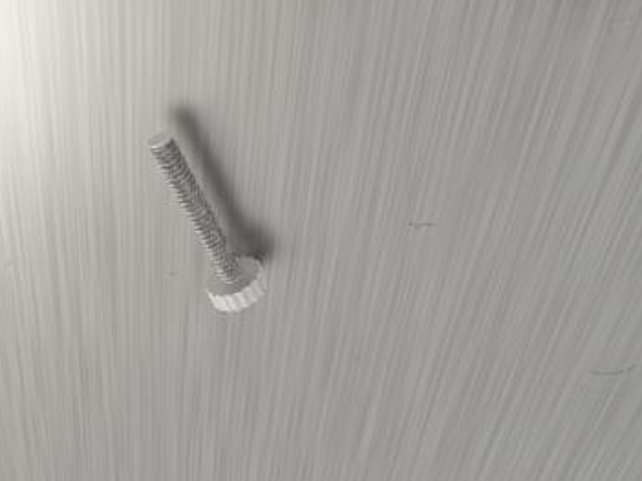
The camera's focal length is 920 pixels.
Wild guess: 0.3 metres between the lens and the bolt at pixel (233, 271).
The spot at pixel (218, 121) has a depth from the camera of 0.2 metres.
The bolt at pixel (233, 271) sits 0.21 metres from the camera.
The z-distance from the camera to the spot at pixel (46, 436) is 0.28 metres.
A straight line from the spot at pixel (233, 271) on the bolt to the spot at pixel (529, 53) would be 0.08 metres long.
